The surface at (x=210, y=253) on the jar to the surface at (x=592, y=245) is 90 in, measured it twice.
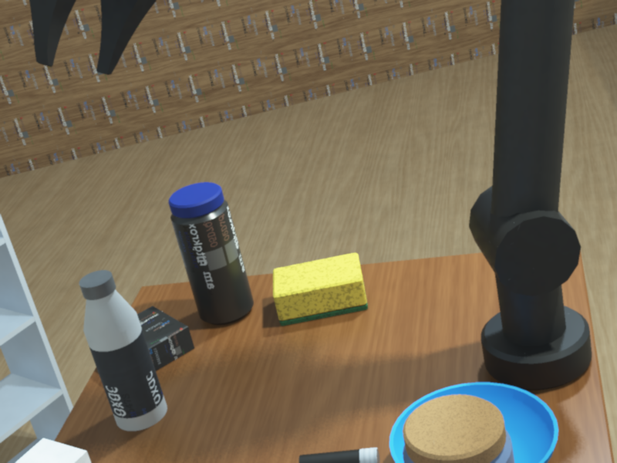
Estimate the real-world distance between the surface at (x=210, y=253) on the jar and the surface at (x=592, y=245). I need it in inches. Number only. 90
